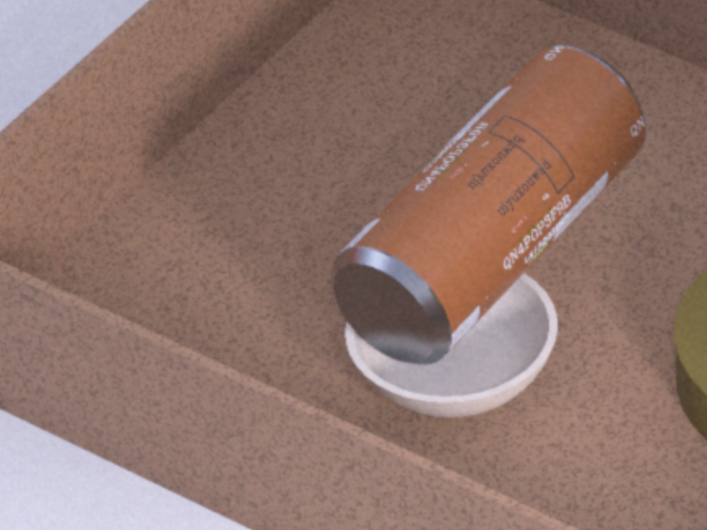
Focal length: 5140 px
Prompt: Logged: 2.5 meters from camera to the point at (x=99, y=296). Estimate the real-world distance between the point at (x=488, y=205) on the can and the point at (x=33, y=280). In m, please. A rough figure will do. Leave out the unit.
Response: 0.2

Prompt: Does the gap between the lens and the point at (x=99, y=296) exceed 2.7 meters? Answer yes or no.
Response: no

